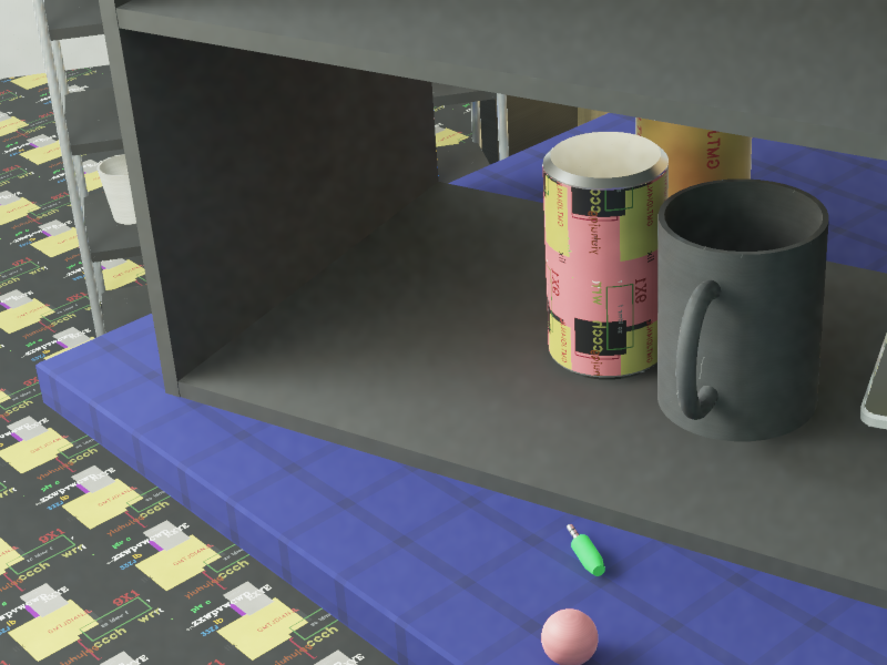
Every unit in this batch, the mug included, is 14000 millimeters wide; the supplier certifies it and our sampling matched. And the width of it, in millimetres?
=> About 82 millimeters, going by the photo. Is 14000 millimeters a typo?
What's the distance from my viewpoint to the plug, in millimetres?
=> Its depth is about 796 millimeters.
